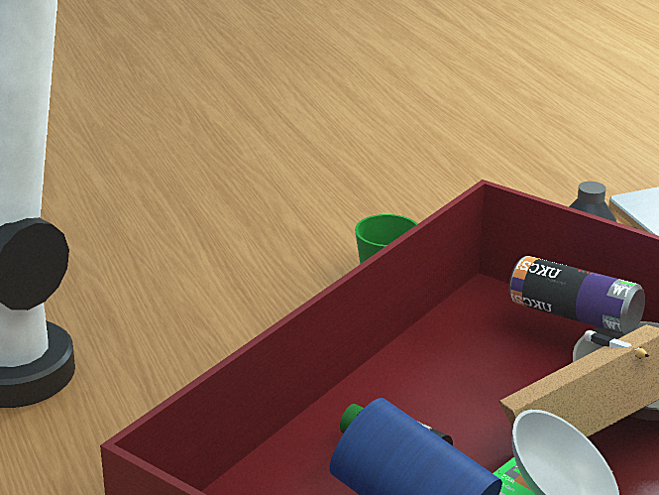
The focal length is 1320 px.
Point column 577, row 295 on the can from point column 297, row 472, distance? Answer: 34.8 centimeters
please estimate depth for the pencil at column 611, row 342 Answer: 125.2 centimeters
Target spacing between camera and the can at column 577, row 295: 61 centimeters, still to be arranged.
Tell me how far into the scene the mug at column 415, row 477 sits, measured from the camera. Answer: 98.2 centimeters
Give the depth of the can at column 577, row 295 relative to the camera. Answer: 136 centimeters
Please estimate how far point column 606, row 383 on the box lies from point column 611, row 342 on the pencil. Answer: 6 centimeters
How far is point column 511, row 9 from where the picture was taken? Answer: 233.6 centimeters
